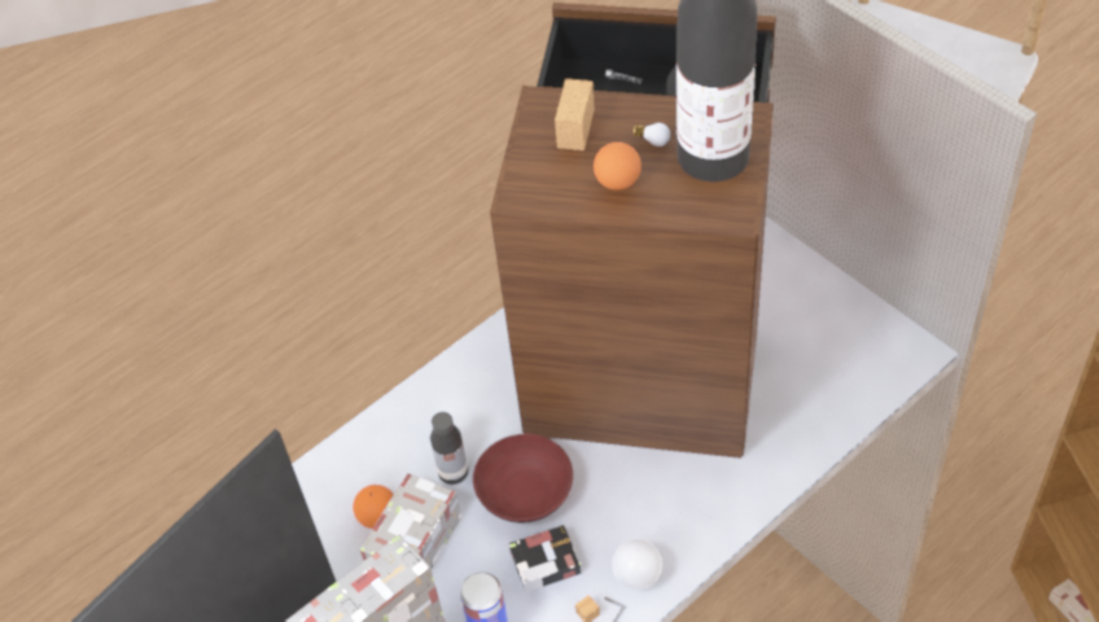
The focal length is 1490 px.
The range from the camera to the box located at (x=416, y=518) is 7 ft.
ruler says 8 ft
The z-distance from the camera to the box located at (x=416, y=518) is 8 ft.
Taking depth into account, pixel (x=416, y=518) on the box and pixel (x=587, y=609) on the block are 1 ft apart.
